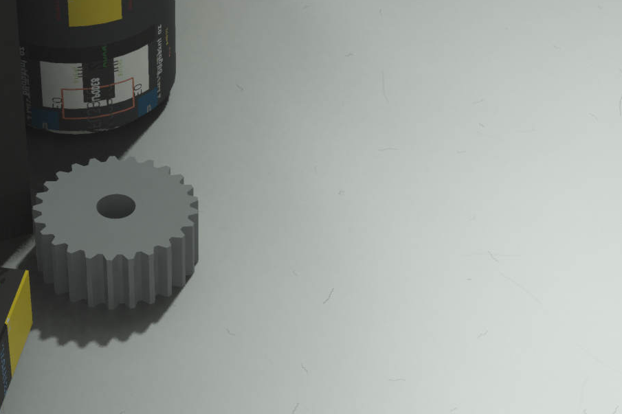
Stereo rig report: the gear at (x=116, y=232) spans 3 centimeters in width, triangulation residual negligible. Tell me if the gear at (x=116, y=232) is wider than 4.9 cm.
No.
